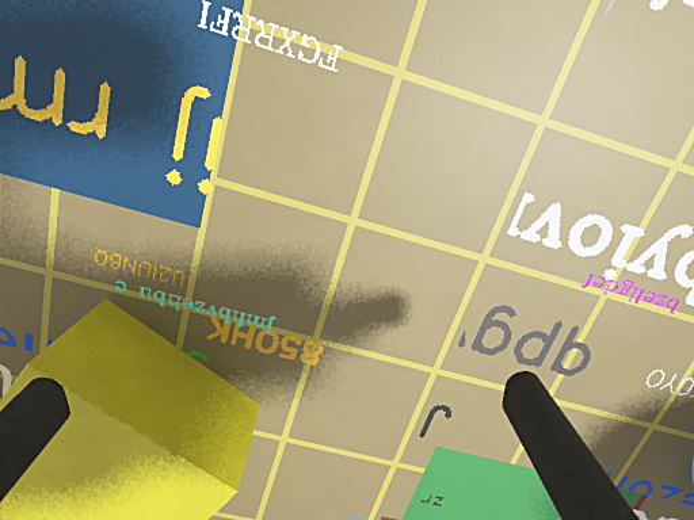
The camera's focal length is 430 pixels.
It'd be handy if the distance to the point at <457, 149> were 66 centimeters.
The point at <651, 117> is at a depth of 11.4 centimeters.
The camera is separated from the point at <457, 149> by 11.6 centimeters.
